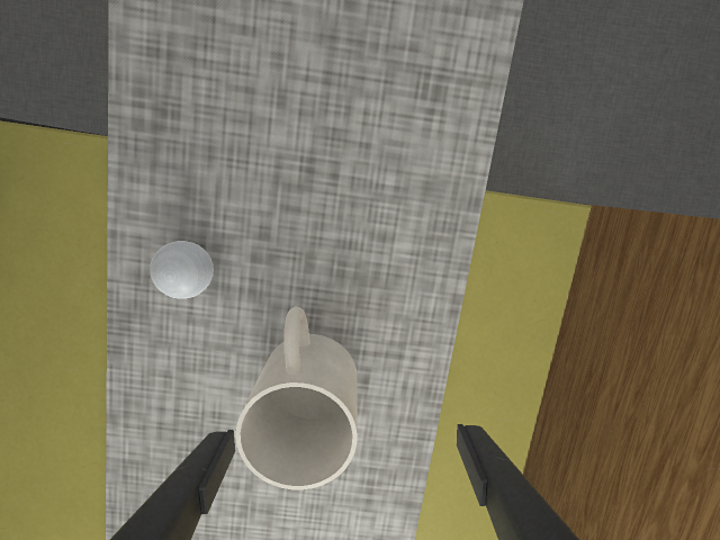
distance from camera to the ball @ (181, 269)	283 mm.
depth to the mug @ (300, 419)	348 mm.
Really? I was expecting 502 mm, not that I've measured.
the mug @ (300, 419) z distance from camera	348 mm.
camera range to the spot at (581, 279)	845 mm.
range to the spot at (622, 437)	667 mm.
